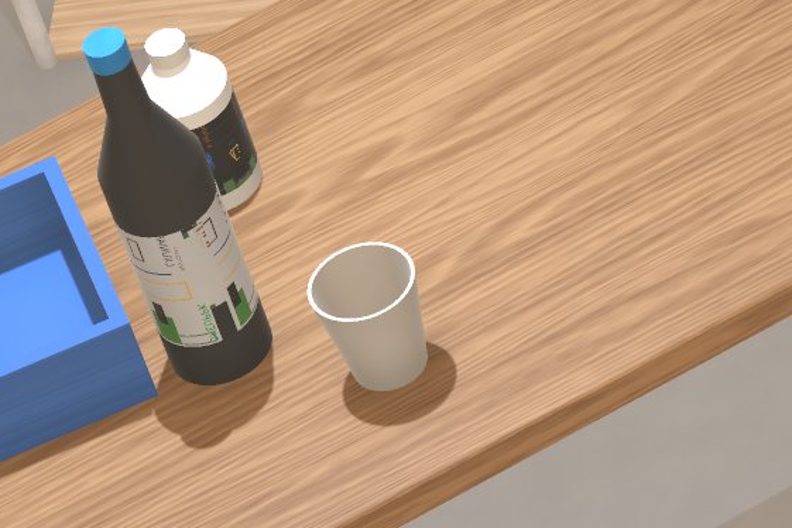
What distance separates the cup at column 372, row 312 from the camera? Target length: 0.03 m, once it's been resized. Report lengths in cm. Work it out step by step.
True size ≈ 10.4 cm
Opposite edges: (355, 244), (377, 390)
Apparent size = √((377 − 355)² + (390 − 244)²) = 148 px
Focal length ≈ 5810 px
Distance = focal length × true size / apparent size = 5810 × 10.4 / 148 = 408.3 cm
